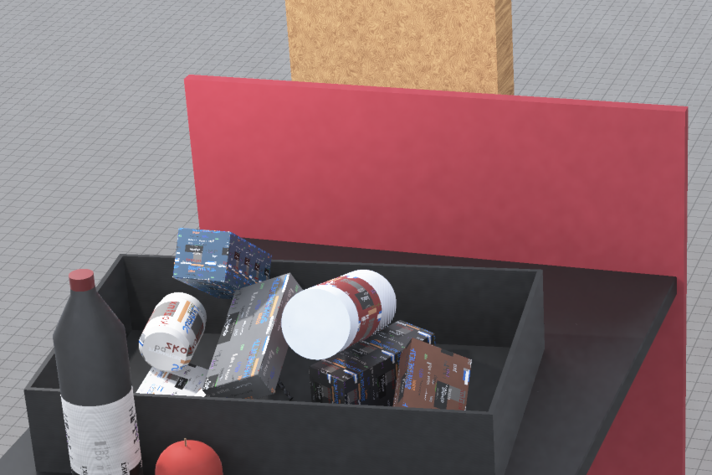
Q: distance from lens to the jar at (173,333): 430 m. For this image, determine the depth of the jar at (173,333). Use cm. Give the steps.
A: 430 m can't be right, so I'll go by the picture.
Real size ≈ 11.2 cm
Edge pixels: (155, 368), (191, 295)
Size in pixels = √((191 − 155)² + (368 − 295)²) = 81 px
Focal length ≈ 2290 px
Depth = focal length × real size / size in pixels = 2290 × 11.2 / 81 = 316.6 cm
